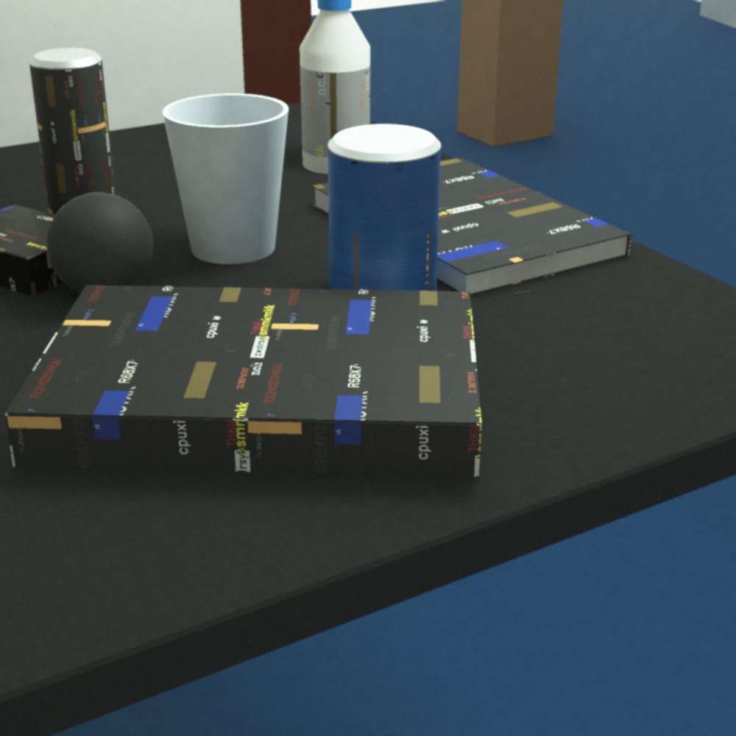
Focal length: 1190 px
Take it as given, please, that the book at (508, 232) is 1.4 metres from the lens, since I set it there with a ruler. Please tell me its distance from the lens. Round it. 1.4 metres.
